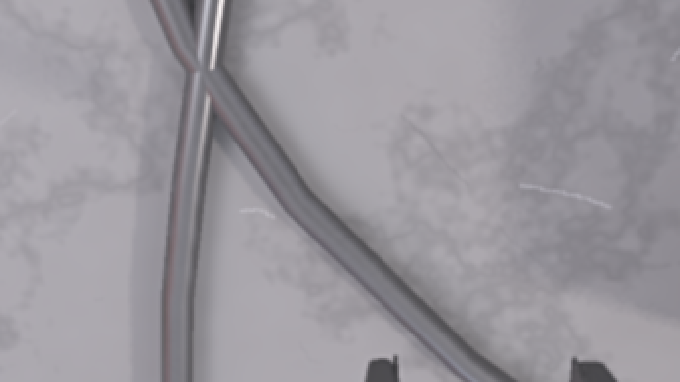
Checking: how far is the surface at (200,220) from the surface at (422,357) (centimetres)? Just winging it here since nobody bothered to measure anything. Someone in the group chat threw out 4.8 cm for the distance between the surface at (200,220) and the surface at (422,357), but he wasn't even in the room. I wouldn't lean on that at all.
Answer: 5.6 cm
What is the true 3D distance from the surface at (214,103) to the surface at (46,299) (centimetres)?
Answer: 5.9 cm
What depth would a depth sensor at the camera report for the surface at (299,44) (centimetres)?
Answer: 17.6 cm
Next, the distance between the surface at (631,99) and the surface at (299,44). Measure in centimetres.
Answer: 6.4 cm
